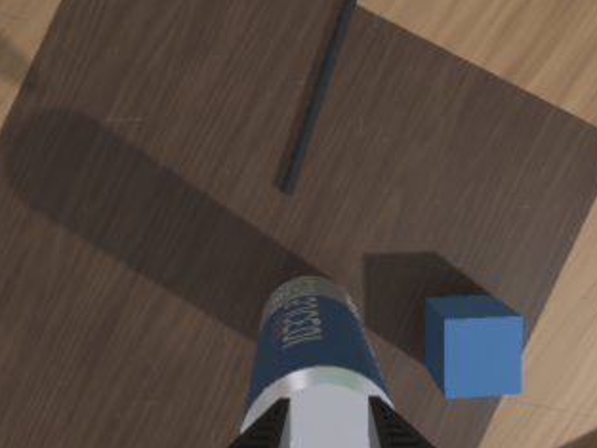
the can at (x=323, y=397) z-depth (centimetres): 17.4
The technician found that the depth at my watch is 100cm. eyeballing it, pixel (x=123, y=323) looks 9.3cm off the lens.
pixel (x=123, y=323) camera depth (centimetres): 30.8
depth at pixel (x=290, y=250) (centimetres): 30.3
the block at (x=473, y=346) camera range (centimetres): 27
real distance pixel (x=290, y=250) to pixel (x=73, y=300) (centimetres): 11.9
